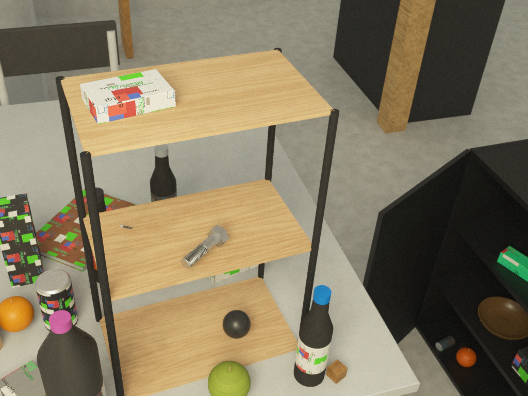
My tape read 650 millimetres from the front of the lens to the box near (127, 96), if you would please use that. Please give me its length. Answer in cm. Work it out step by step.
Depth ≈ 65.0 cm, as given
Opposite edges: (85, 104), (171, 87)
Span in the image = √((171 − 85)² + (104 − 87)²) = 88 px
Focal length ≈ 630 px
Real span = depth × span in the image ÷ focal length = 65.0 × 88 ÷ 630 = 9.1 cm
